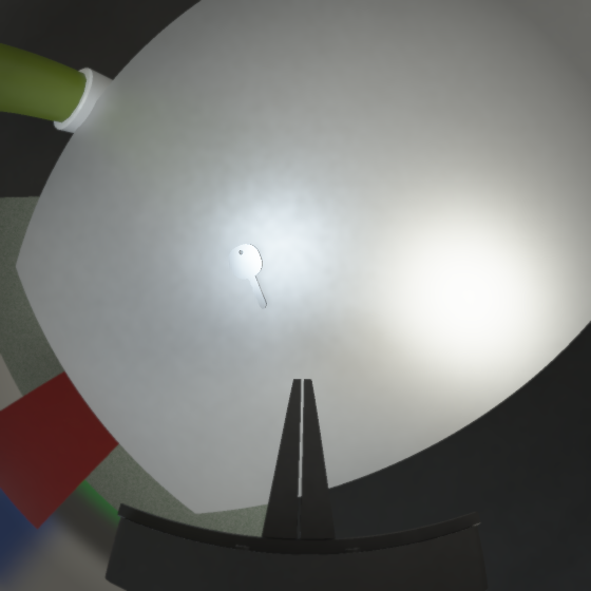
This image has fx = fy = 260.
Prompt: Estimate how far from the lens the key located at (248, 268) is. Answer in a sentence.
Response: The key located at (248, 268) sits 0.211 m from the camera.

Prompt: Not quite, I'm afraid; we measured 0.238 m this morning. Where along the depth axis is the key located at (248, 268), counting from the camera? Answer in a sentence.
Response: Along the camera's viewing axis, the key located at (248, 268) is 0.238 m out.

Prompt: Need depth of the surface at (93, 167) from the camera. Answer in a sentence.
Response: The depth at the surface at (93, 167) is 0.245 m.

